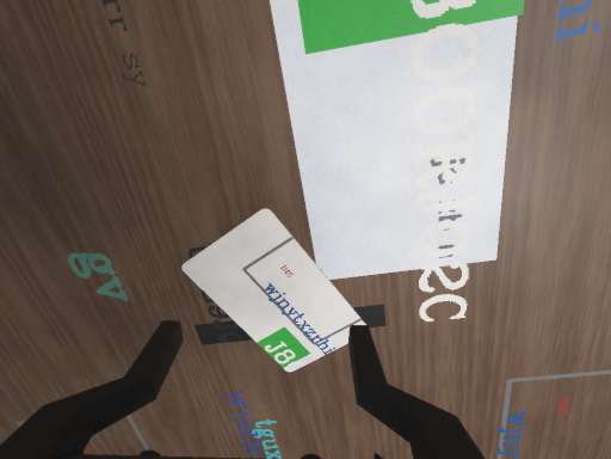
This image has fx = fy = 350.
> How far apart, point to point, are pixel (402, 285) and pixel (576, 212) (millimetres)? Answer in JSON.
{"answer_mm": 79}
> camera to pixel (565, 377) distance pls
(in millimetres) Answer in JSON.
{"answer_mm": 194}
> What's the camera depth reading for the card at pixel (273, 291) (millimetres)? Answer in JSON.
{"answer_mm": 173}
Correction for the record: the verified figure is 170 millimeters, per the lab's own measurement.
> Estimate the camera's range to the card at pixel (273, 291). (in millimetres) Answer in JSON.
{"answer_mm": 170}
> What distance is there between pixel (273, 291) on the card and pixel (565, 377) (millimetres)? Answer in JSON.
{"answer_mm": 164}
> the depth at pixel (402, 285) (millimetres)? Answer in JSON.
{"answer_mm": 167}
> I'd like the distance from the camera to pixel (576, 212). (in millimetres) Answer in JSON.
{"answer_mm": 148}
